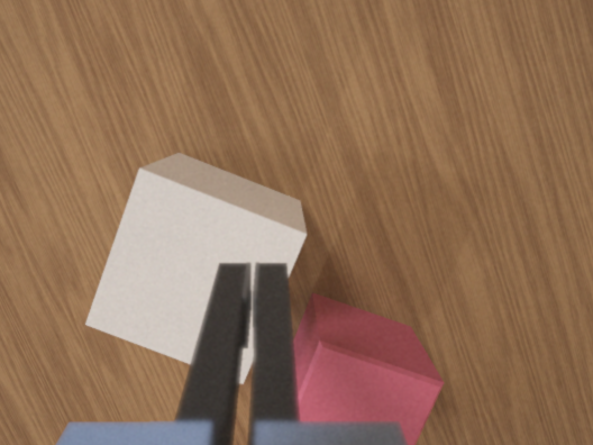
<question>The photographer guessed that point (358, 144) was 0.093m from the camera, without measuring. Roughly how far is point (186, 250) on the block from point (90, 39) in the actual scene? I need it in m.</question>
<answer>0.1</answer>
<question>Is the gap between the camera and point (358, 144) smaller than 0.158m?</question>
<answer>No.</answer>
